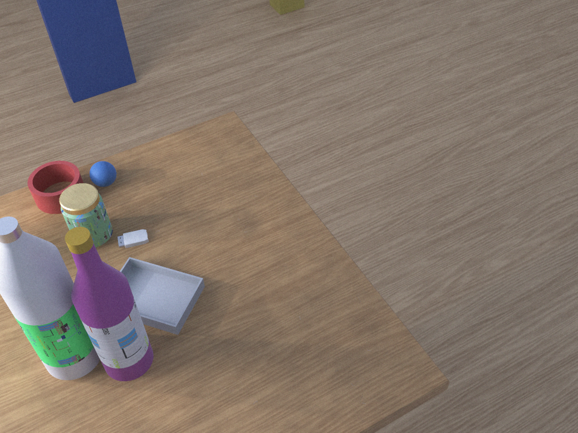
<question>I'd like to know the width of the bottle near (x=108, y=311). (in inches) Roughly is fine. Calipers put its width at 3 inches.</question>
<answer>It's 3 inches.</answer>
